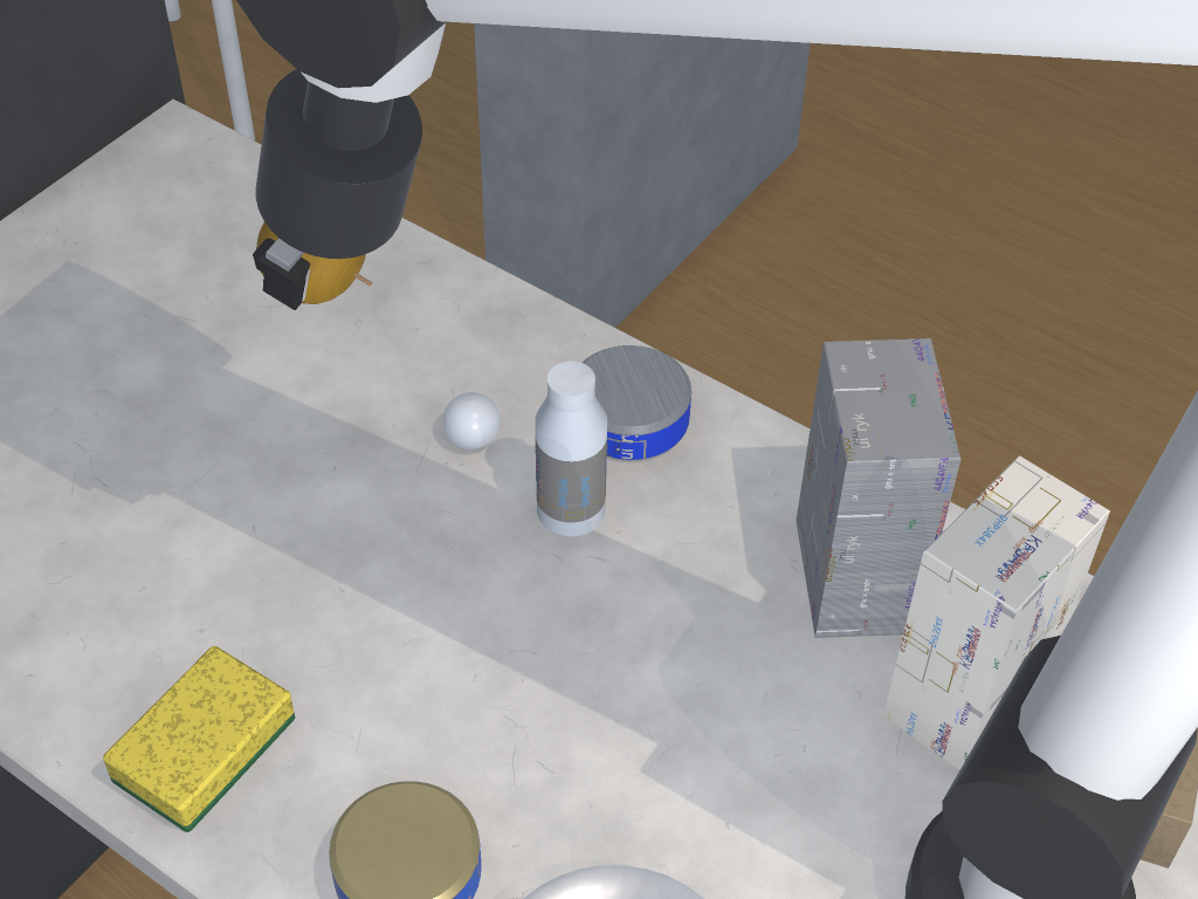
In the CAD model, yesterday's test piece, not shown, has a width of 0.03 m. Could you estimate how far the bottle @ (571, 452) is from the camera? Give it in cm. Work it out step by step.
Physical size ≈ 4.5 cm
Edges: (536, 448), (606, 448)
Apparent size = 606 − 536 = 70 px
Focal length ≈ 1780 px
Distance from the camera = focal length × physical size / apparent size = 1780 × 4.5 / 70 = 114.4 cm
